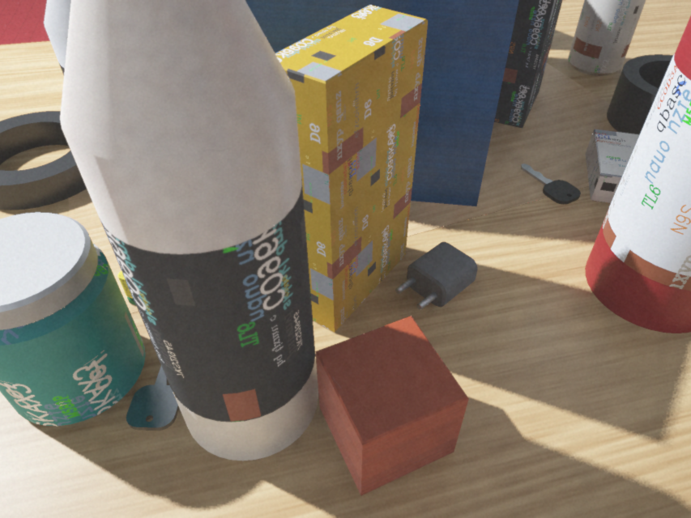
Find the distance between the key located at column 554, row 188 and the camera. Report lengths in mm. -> About 450mm
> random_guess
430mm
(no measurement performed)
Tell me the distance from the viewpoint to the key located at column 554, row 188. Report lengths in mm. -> About 450mm
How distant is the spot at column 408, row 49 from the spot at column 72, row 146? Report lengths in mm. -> About 174mm
